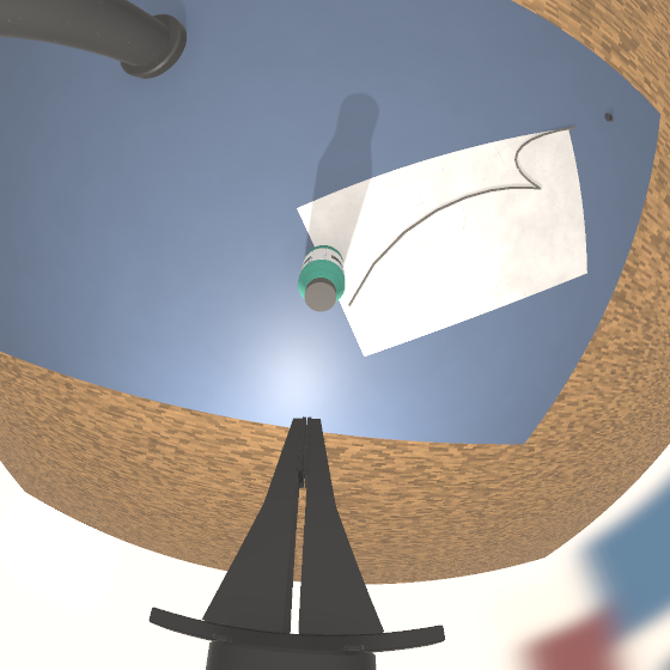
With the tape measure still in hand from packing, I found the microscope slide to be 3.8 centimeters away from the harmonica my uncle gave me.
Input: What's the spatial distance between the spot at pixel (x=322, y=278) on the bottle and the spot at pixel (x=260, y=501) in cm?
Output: 222.2
